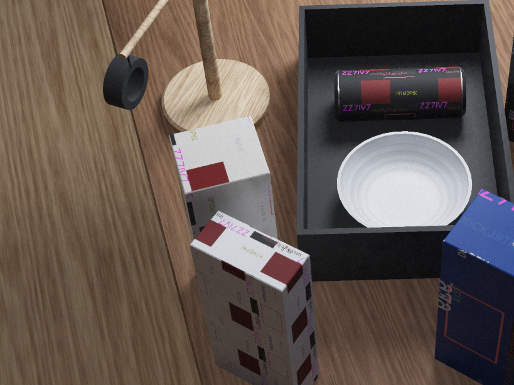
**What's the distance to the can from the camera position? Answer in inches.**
roughly 46.4 inches

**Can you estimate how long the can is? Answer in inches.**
roughly 5.2 inches

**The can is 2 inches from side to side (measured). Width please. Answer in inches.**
2 inches

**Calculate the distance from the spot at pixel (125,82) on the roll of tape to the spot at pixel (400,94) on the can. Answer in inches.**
roughly 11.4 inches

